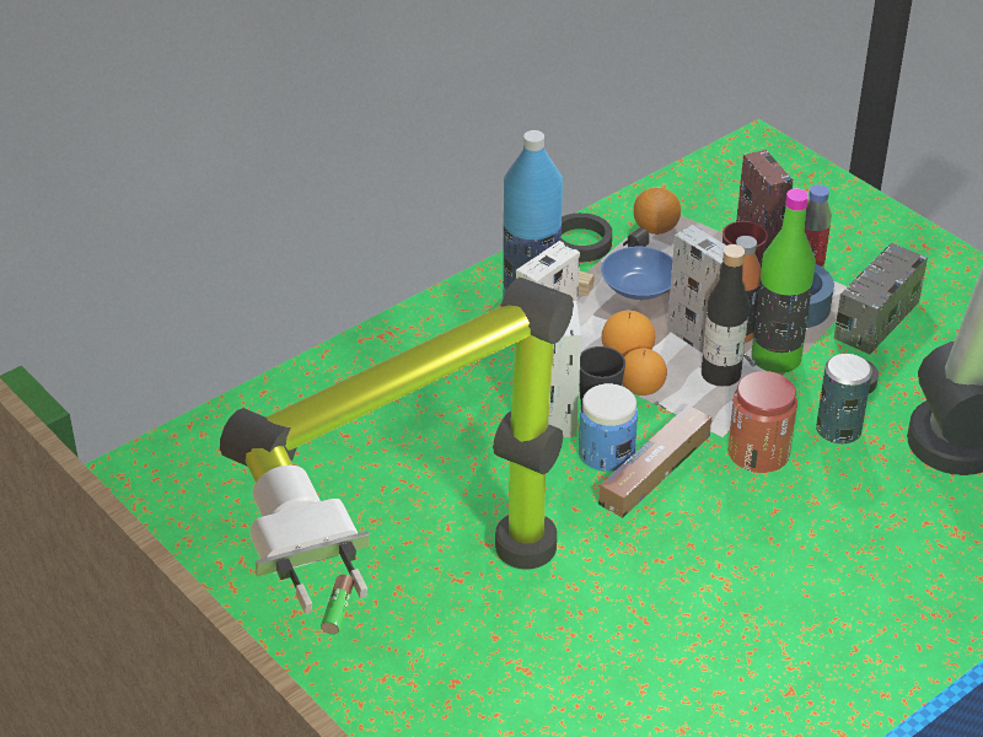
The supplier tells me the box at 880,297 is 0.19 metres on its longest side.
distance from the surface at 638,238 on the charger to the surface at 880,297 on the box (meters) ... 0.43
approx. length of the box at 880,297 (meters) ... 0.19
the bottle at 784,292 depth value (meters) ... 2.87
